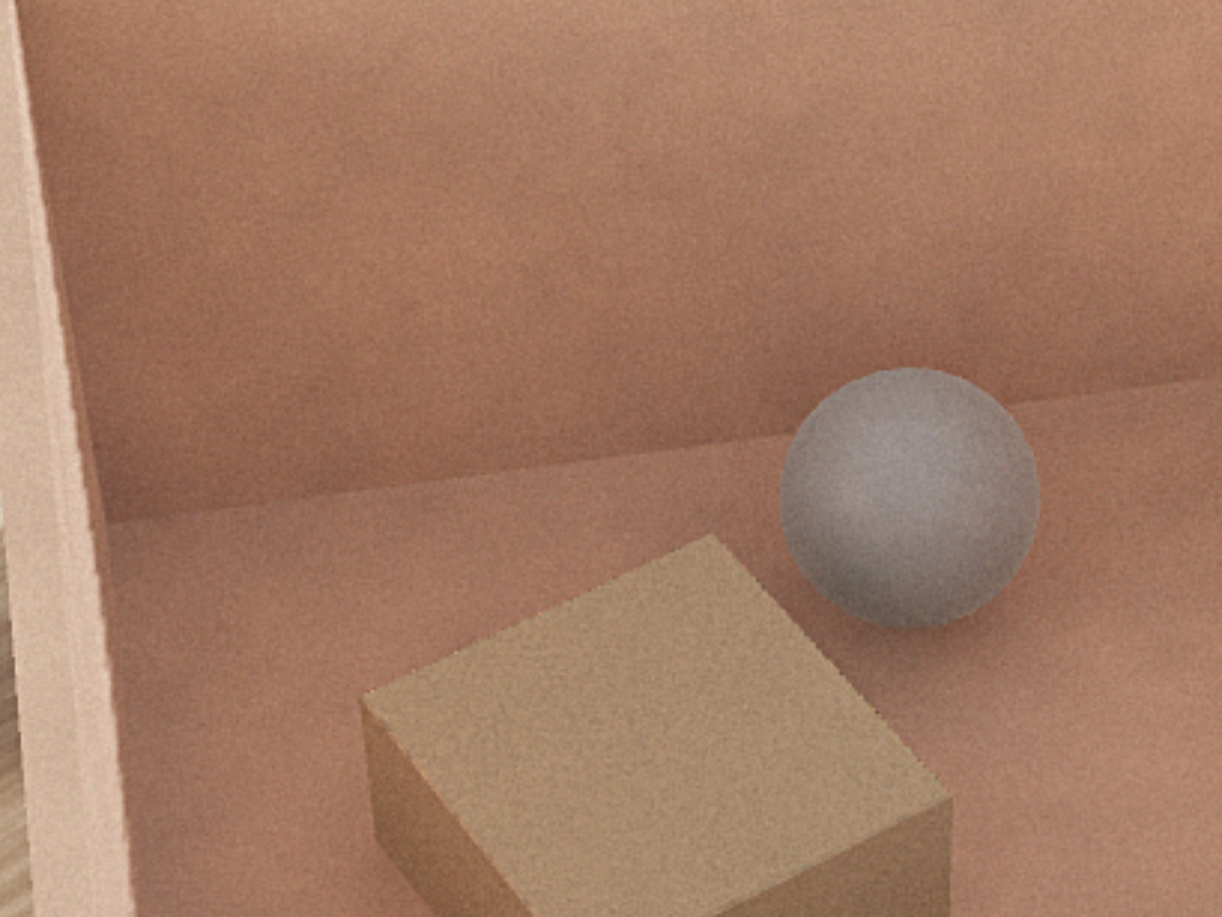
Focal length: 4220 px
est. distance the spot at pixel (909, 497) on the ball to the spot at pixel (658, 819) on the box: 10.2 cm
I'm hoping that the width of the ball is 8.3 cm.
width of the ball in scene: 5.5 cm
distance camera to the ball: 89 cm
